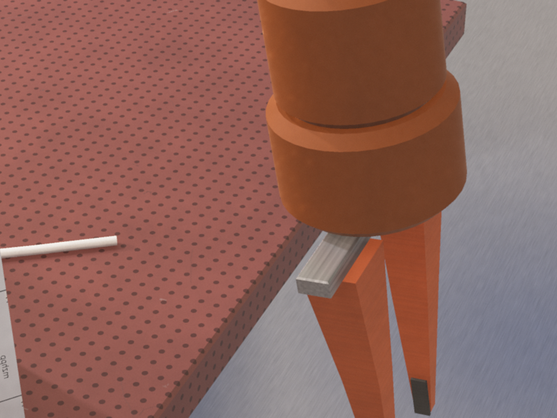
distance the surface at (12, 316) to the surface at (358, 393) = 28.8 cm.
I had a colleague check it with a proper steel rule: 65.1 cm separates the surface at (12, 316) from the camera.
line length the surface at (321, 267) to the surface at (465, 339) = 145.2 cm.
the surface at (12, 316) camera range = 65.1 cm.
